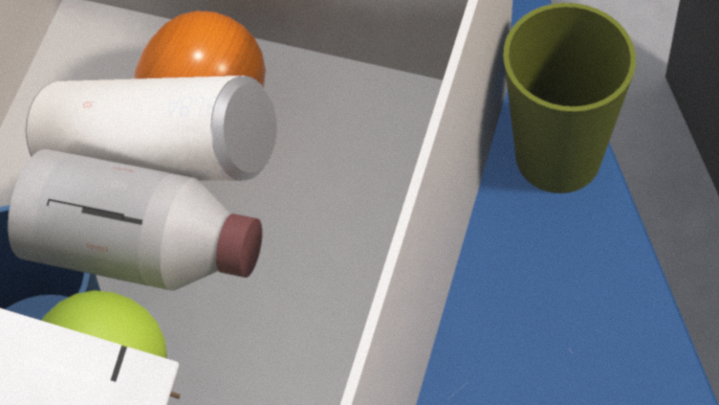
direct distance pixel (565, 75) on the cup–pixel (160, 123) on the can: 0.277 m
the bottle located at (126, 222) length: 0.127 m
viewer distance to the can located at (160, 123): 0.906 m
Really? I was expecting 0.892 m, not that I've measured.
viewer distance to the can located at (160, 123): 0.906 m
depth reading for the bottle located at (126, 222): 0.882 m
